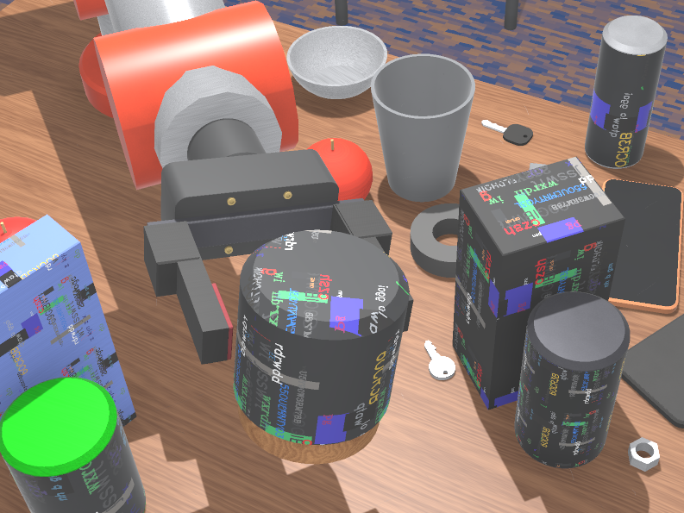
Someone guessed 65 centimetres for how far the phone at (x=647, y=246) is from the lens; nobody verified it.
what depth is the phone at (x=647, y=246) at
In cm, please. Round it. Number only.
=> 88
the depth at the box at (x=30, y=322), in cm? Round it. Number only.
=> 67
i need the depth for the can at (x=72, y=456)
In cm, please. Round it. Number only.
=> 65
